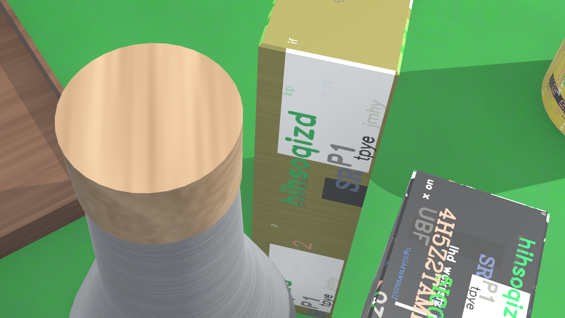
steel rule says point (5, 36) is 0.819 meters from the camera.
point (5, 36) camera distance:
0.819 meters.
